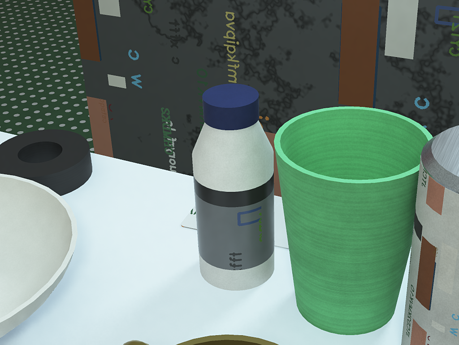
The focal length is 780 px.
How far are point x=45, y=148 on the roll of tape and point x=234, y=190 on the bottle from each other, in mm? 217 mm
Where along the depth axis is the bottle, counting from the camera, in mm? 415 mm
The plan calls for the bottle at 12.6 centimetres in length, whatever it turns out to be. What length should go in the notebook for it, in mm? 119 mm
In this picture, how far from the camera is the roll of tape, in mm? 579 mm
